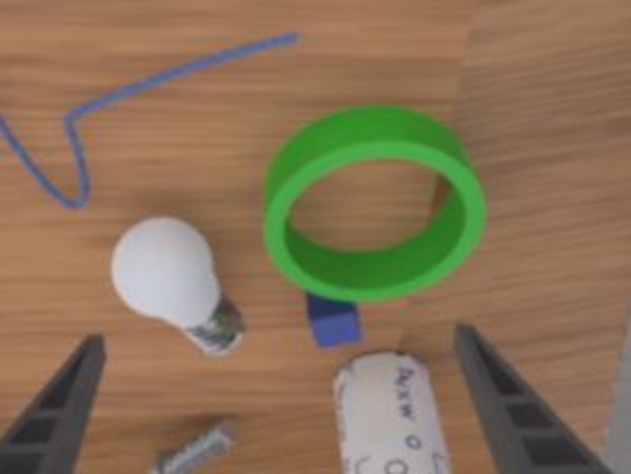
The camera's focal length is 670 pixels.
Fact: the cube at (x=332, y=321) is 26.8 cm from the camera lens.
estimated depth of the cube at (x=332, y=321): 26.8 cm
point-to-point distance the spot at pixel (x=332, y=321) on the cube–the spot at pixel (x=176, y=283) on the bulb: 7 cm
